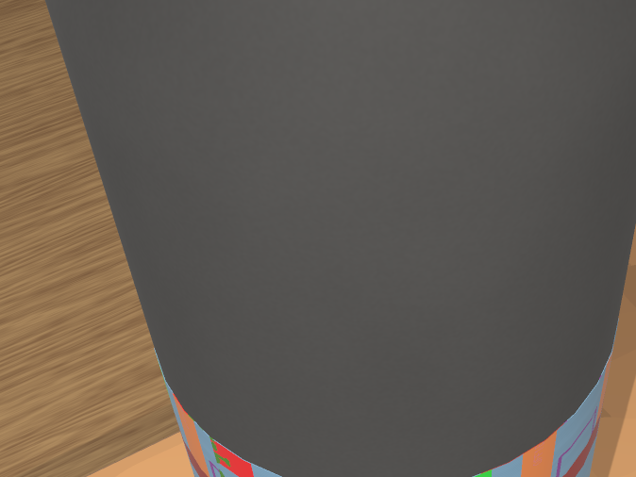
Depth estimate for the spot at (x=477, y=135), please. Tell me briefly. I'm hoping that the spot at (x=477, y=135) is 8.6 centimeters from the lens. The distance from the camera to the spot at (x=477, y=135) is 11.8 centimeters.
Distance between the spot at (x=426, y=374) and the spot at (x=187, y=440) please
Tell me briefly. Straight-line distance, the spot at (x=426, y=374) to the spot at (x=187, y=440): 6.7 centimeters.
